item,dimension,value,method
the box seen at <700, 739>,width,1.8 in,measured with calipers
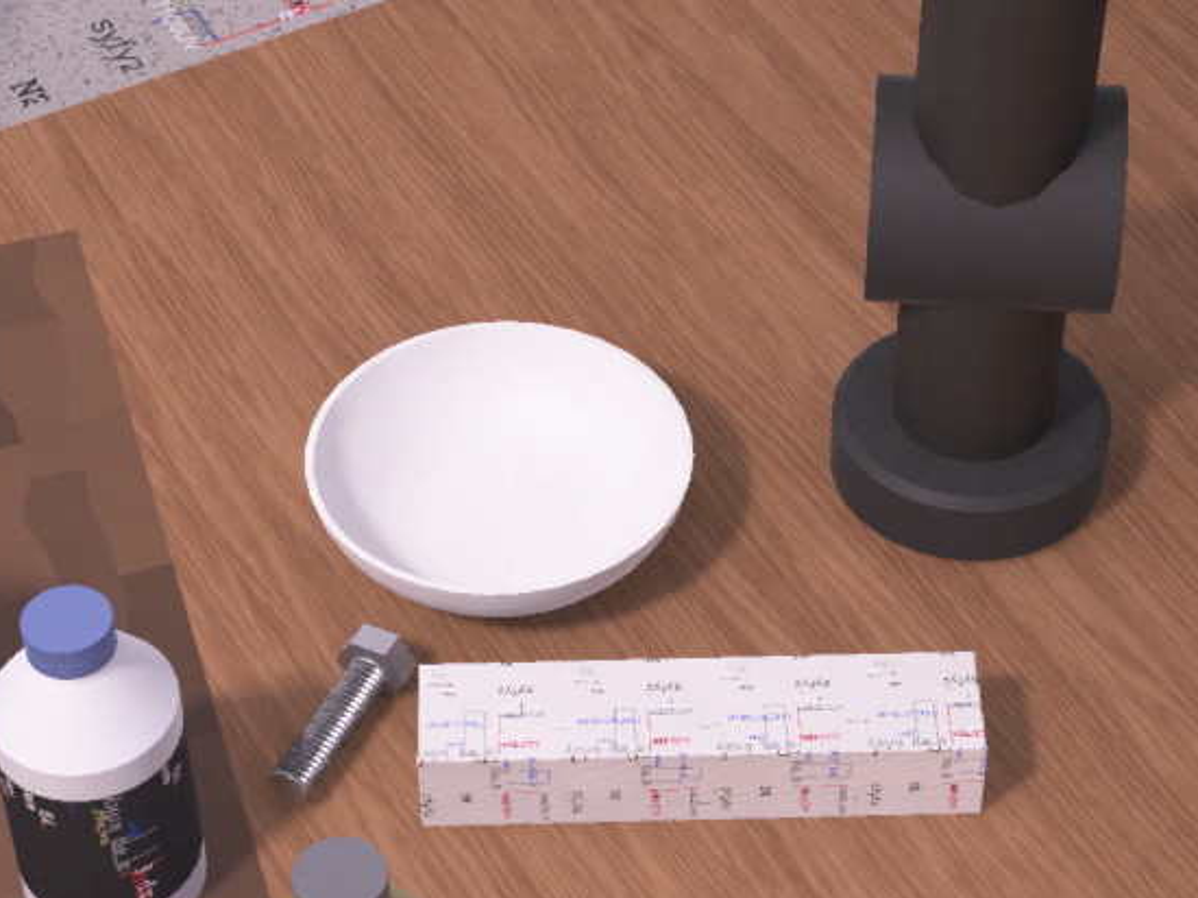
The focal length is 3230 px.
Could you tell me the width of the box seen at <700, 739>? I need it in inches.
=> 1.8 in
